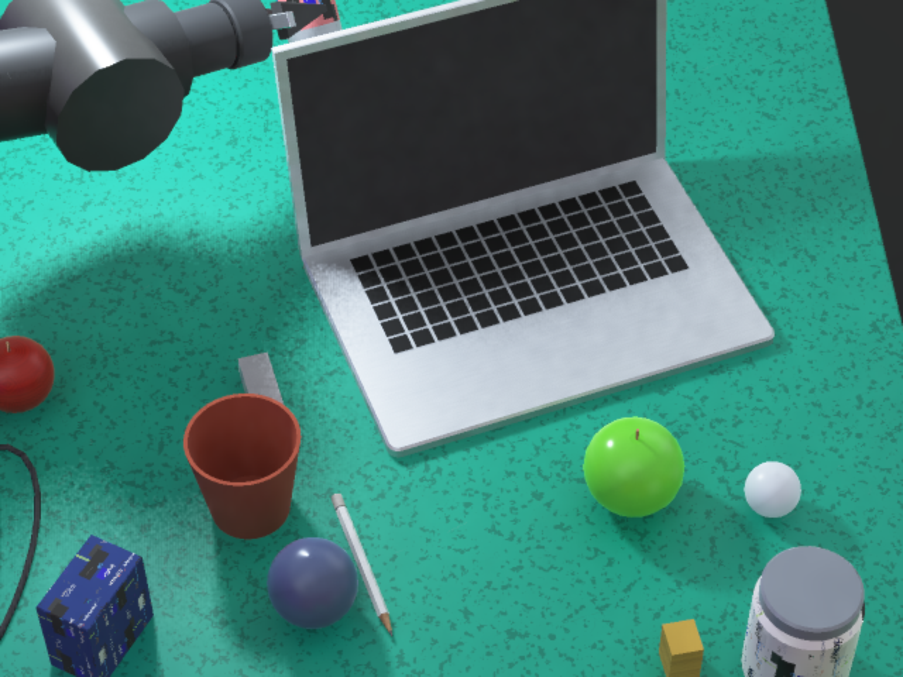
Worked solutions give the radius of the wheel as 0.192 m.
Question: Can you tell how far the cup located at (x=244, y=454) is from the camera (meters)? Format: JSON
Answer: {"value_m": 1.65}

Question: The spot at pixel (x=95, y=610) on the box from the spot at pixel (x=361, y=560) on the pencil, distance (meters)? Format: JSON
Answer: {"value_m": 0.21}

